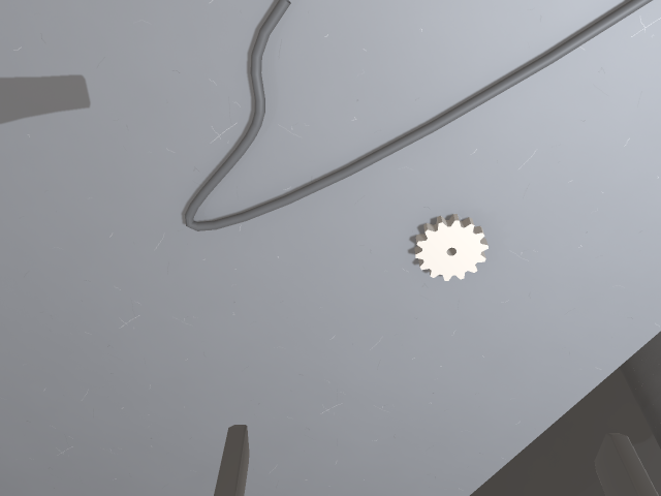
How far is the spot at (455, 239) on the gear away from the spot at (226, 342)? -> Just about 0.19 m.
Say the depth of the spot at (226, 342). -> I'd say 0.457 m.
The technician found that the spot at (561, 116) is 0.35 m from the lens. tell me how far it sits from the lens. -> Depth: 0.35 m.
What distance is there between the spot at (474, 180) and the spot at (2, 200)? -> It comes to 0.307 m.
